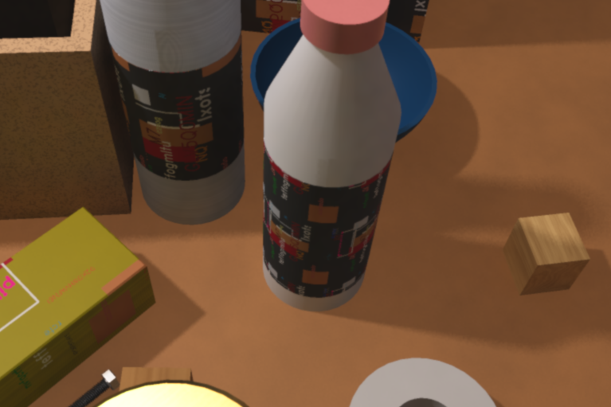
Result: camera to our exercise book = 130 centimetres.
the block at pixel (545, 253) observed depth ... 37 centimetres
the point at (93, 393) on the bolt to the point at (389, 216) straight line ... 19 centimetres
